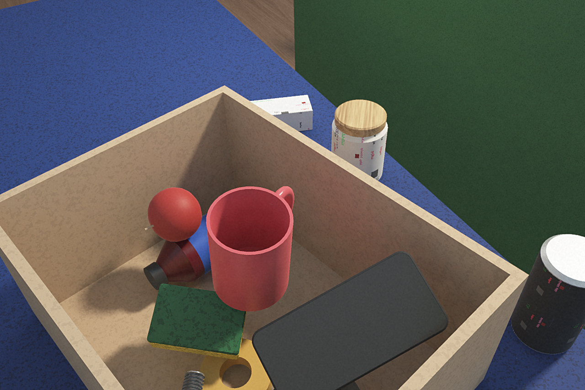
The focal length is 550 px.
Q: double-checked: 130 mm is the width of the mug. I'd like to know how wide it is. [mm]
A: 130 mm
